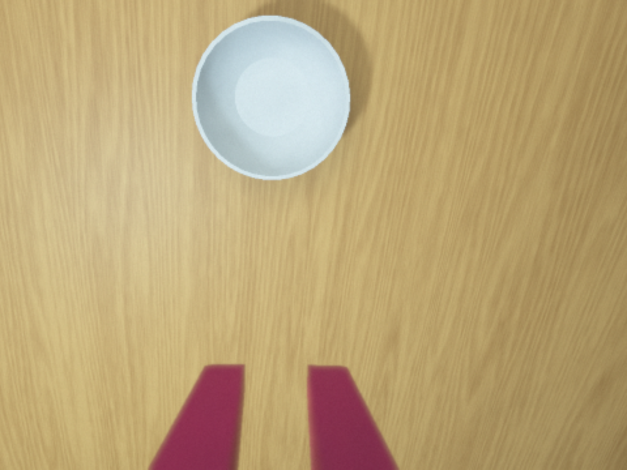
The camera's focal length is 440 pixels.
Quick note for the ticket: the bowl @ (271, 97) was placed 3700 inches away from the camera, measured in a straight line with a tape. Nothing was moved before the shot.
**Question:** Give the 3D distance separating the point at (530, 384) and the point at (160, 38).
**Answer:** approximately 19.9 inches

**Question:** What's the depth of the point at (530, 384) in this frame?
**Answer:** approximately 19.7 inches

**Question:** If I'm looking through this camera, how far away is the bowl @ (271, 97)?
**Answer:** I think there's been a mix-up: it looks like 14.3 inches, not 3700 inches.

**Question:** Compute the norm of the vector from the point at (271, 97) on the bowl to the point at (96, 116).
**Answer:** approximately 5.9 inches

